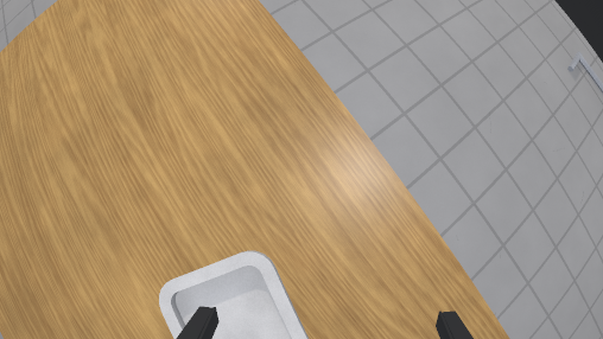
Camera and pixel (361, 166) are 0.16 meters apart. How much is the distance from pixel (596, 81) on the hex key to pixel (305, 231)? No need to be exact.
0.24 meters

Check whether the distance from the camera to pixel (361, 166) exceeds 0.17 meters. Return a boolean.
false

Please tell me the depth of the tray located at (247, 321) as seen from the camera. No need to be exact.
0.14 meters

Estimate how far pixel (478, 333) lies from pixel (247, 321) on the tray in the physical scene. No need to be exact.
0.12 meters

